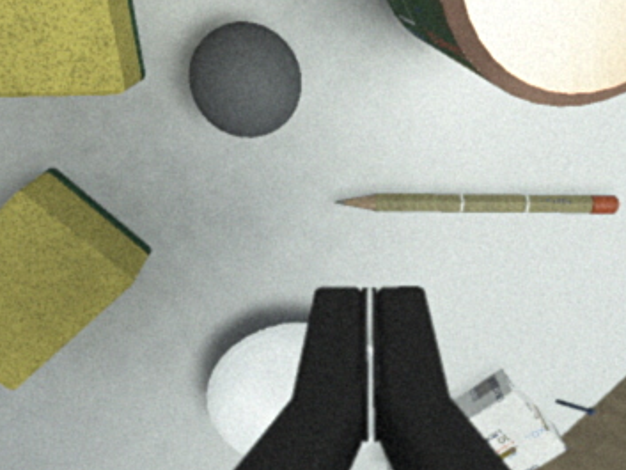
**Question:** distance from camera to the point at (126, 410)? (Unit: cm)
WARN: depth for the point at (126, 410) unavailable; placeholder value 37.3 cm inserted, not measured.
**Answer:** 31.8

